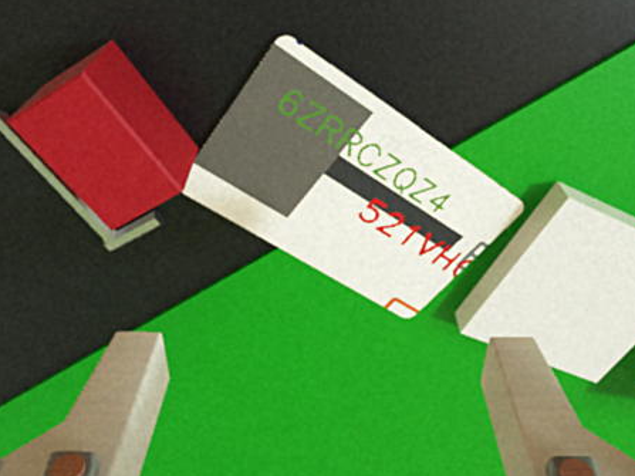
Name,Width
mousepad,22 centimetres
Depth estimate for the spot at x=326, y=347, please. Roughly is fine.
21 centimetres.
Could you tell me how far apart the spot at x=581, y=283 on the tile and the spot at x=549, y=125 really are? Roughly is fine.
5 centimetres.
